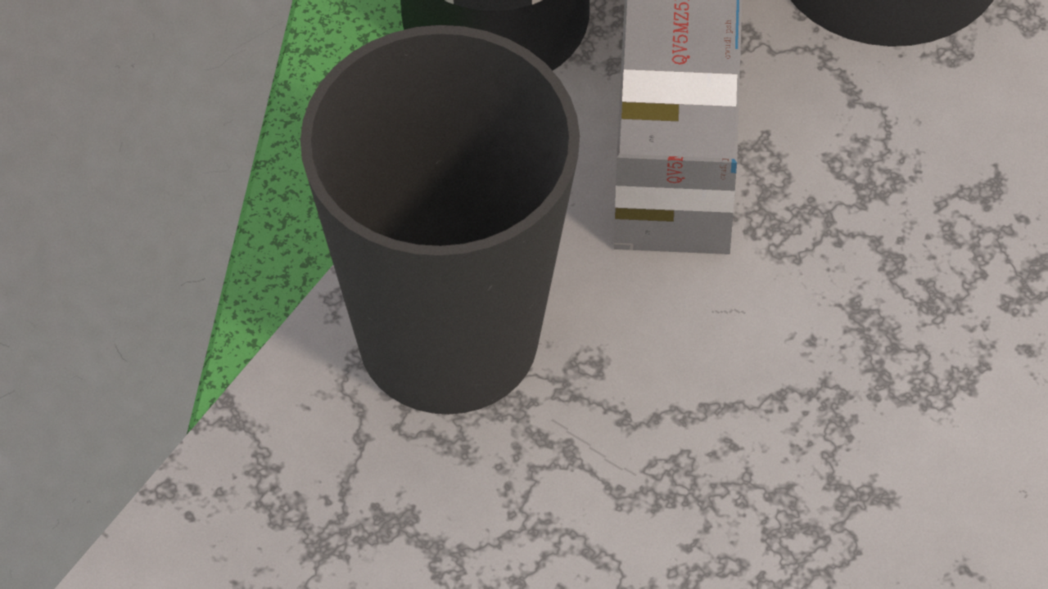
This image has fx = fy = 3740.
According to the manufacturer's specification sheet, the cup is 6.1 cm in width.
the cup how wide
6.1 cm
